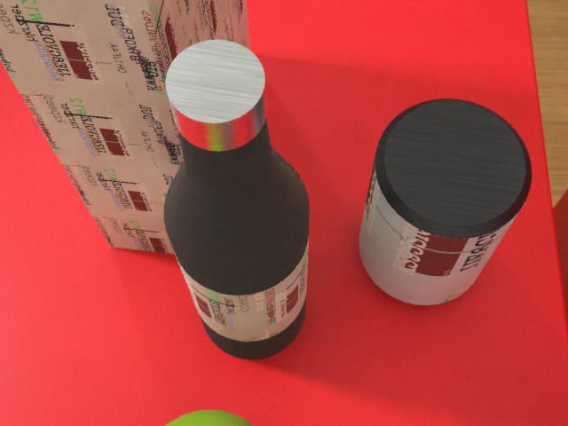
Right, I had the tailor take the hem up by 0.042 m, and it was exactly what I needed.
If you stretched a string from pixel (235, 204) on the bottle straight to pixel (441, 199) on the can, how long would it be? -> 0.115 m
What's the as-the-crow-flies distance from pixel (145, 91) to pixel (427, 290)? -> 0.197 m
